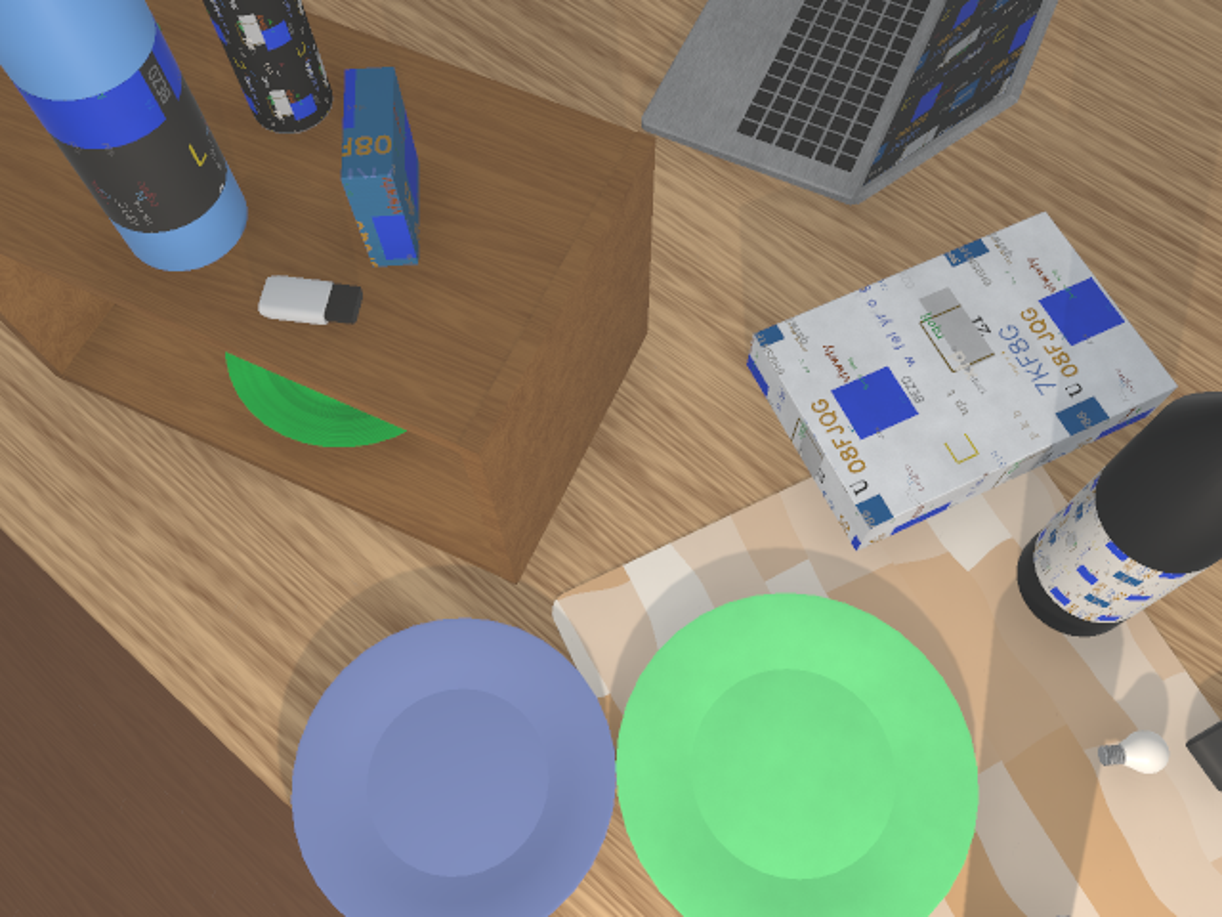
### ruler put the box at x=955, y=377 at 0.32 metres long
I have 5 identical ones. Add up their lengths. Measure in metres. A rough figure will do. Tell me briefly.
That comes to 1.6 metres.

